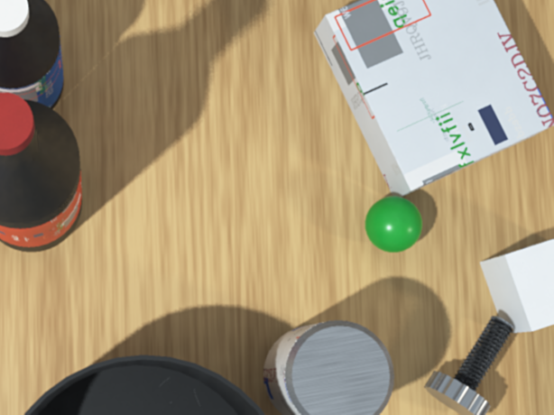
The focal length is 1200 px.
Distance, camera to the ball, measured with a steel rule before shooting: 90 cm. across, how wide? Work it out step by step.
Distance ≈ 90.0 cm (from the question)
Edges: (364, 224), (421, 224)
Apparent span = 421 - 364 = 57 px
True span = distance × apparent span / focal length = 90.0 × 57 / 1200 = 4.3 cm
